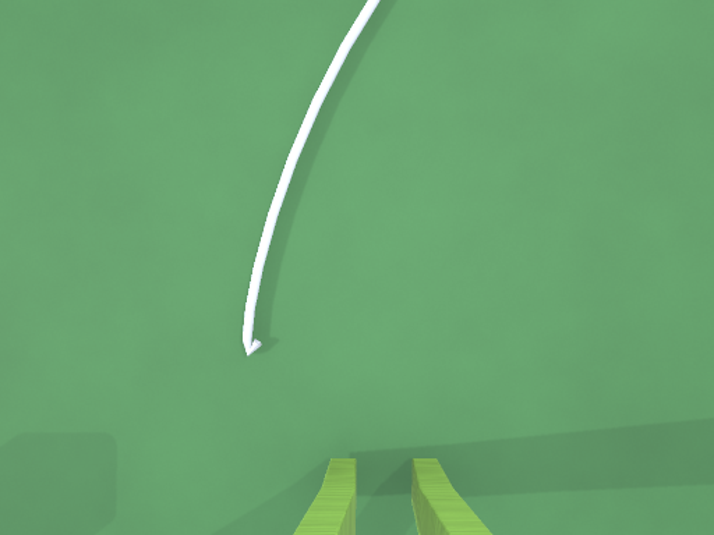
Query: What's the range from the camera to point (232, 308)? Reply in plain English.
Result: Estimated at 153 mm.
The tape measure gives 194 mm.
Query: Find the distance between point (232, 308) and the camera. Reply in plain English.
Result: Based on your figure, 194 mm.
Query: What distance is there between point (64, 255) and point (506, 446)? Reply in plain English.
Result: It comes to 231 mm.
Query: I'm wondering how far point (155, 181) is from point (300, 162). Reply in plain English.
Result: It comes to 69 mm.
